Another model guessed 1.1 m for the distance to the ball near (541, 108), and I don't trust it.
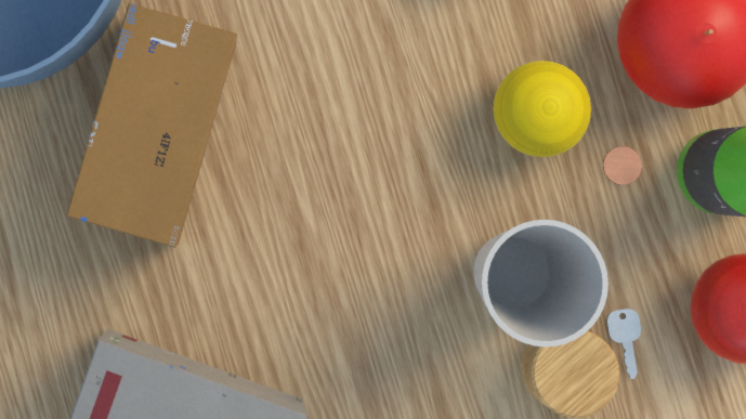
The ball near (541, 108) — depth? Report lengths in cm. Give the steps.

Physical span ~ 5.5 cm
Opposite edges: (494, 108), (590, 108)
Apparent span = 590 - 494 = 96 px
Focal length ~ 1790 px
Depth = focal length * physical span / apparent span = 1790 * 5.5 / 96 = 102.6 cm
